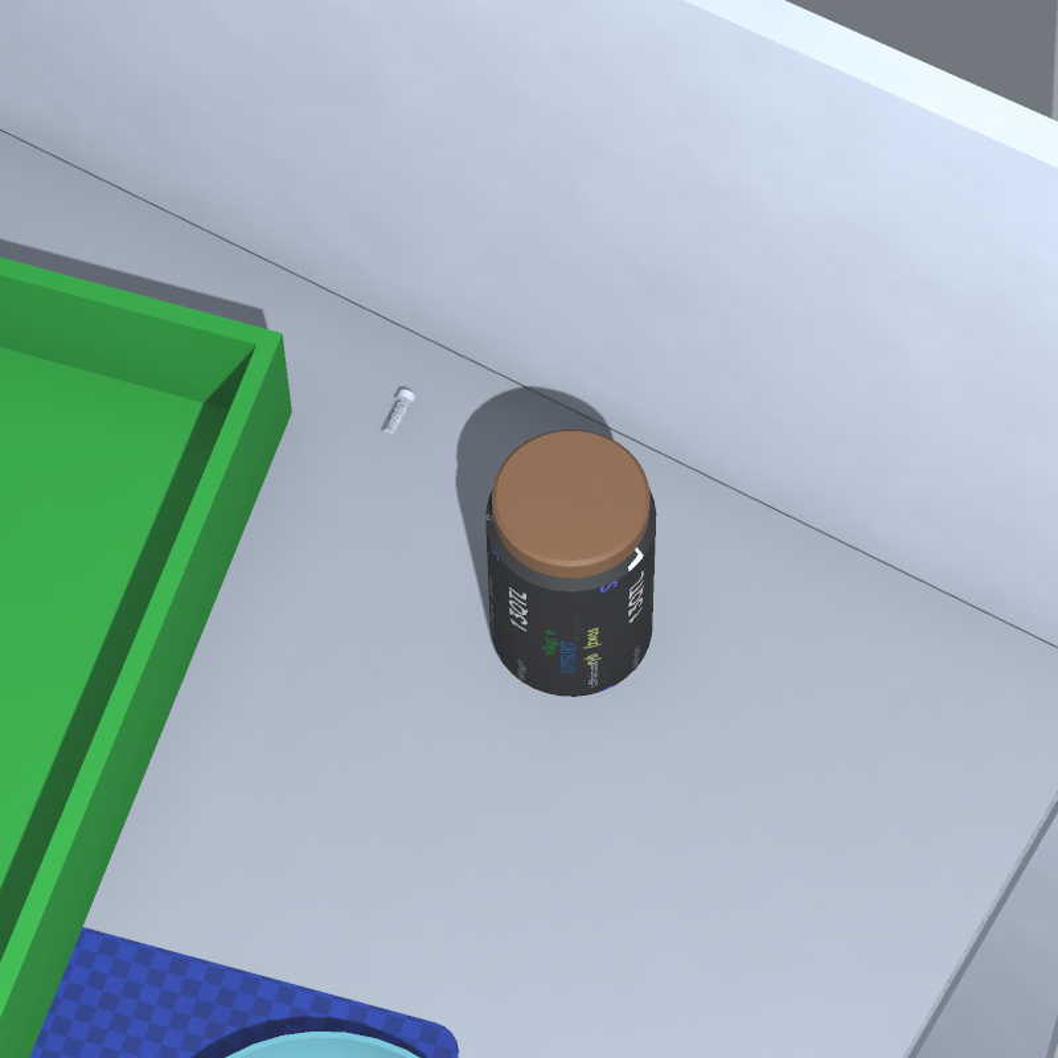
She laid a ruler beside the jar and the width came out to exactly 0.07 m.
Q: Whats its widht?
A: 0.07 m
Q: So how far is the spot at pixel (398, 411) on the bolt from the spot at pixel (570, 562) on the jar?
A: 0.2 m
